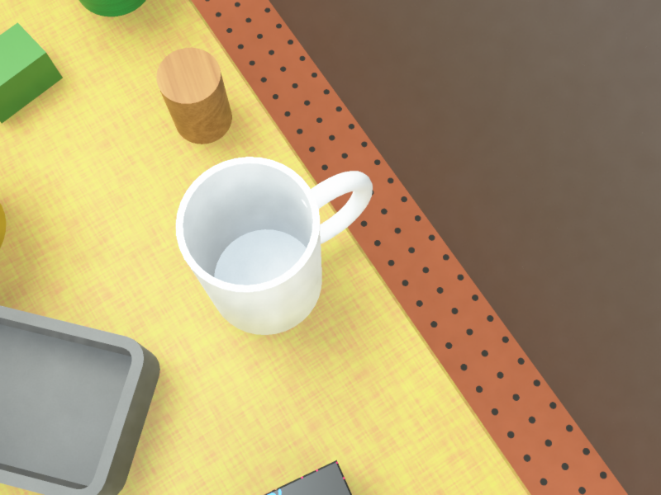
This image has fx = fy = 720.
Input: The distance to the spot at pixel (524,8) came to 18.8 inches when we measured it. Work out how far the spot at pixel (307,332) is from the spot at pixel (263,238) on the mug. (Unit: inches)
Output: 1.9 inches
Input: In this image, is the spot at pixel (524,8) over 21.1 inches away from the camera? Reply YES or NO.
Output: NO
